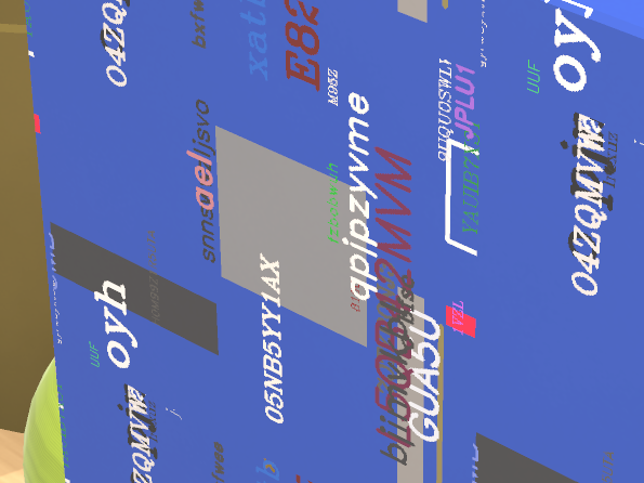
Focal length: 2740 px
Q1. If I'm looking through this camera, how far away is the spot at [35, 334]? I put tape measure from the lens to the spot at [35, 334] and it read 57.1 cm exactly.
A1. 57.1 cm

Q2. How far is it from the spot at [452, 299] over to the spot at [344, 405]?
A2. 3.1 cm

